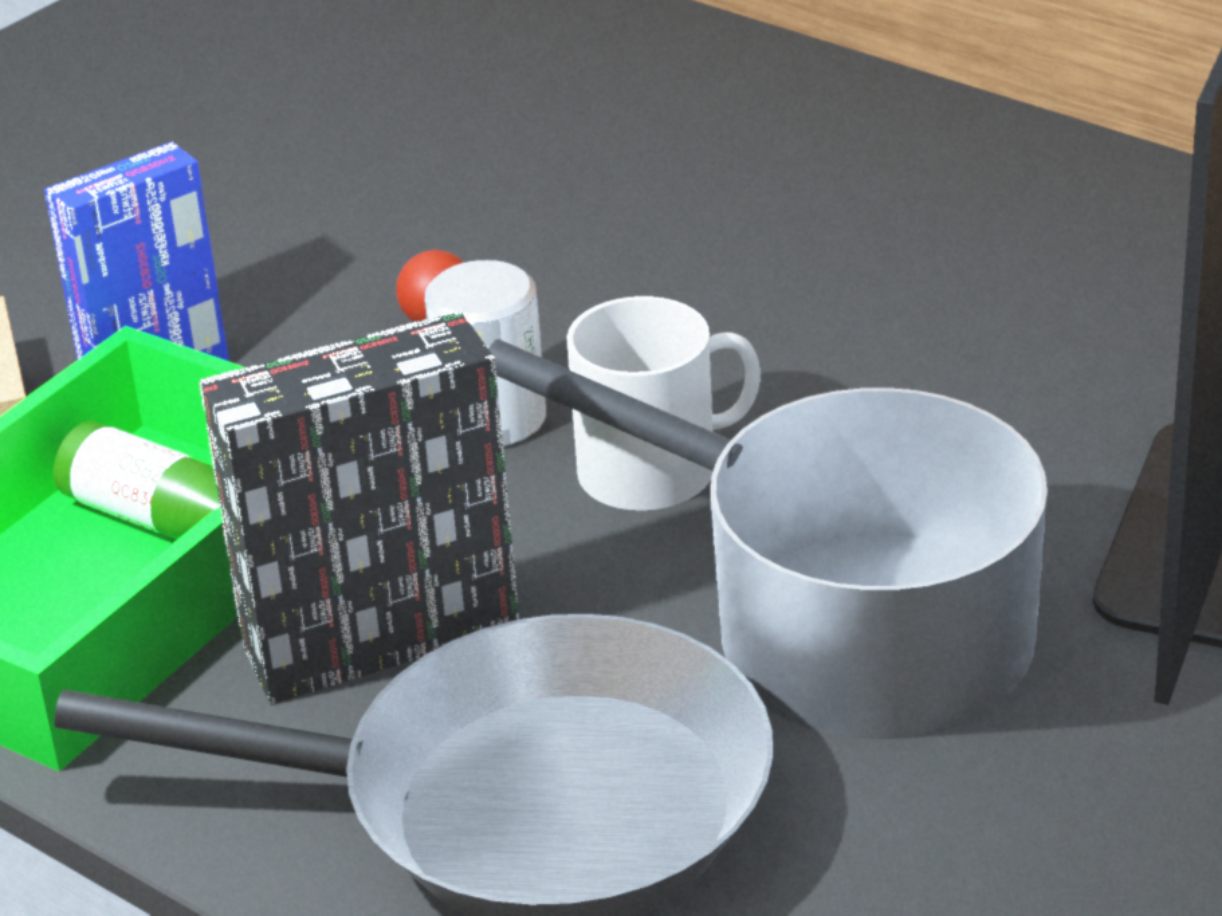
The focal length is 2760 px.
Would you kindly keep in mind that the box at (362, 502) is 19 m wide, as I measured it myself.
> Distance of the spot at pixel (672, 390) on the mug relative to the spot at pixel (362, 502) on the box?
0.24 m
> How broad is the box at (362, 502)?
Roughly 0.17 m. The 19 m figure must have the wrong number or unit.
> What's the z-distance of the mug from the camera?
1.77 m
